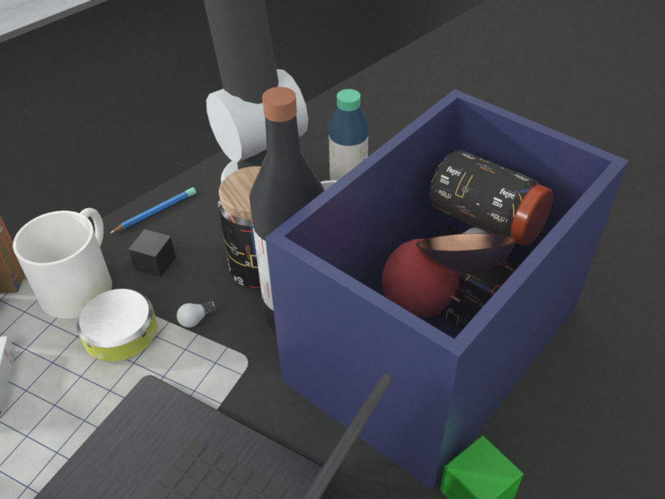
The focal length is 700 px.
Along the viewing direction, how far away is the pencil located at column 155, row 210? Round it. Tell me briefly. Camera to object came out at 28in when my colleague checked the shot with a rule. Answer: It's 28in, as stated.
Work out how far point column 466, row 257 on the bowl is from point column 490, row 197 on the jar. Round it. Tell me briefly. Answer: Straight line: 3in.
